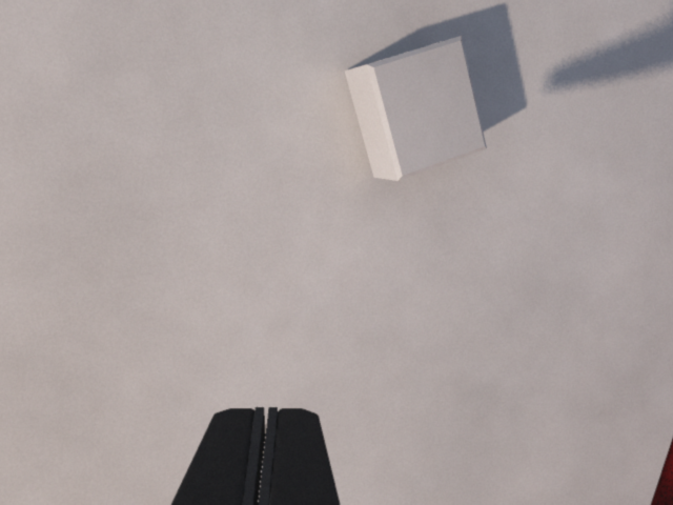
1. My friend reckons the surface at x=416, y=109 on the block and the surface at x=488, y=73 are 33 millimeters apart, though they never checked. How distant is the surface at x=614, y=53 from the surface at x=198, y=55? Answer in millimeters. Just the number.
152
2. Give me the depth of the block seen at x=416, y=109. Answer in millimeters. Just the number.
197
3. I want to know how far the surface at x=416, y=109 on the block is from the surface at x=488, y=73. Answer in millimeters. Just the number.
46
